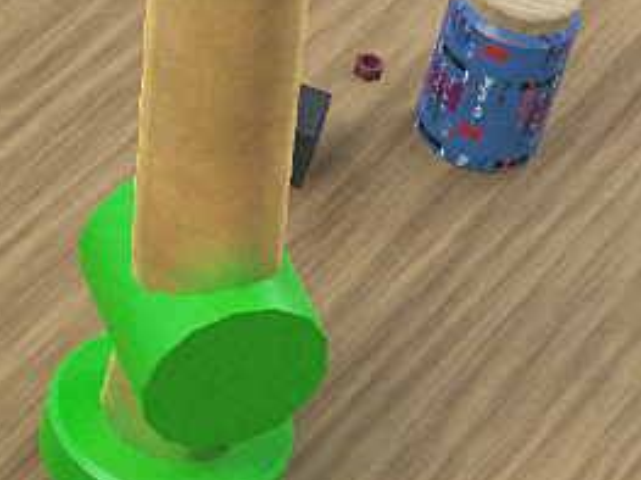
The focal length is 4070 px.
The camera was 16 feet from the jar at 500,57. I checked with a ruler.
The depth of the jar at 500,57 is 16 feet.
